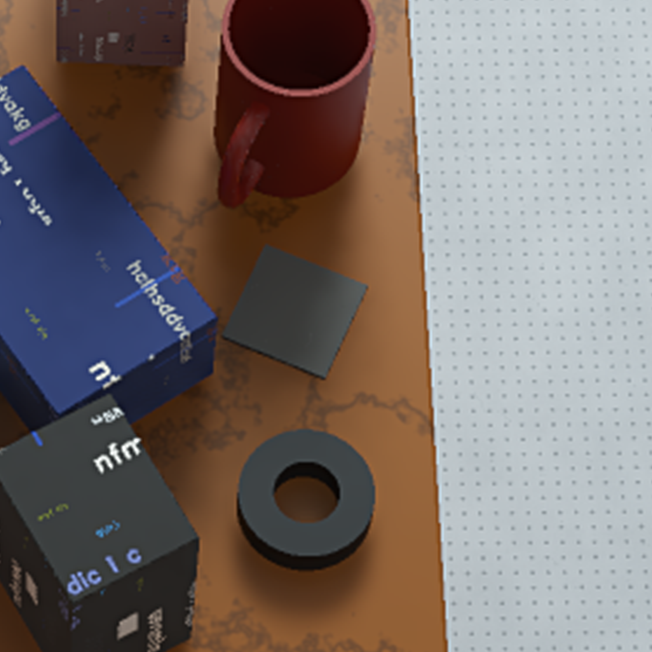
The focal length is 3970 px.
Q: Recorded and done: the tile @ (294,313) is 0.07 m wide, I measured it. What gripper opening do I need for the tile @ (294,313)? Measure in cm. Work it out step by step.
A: Real size ~ 7.0 cm, as given
There's nothing to calculate: the width is 7.0 cm.
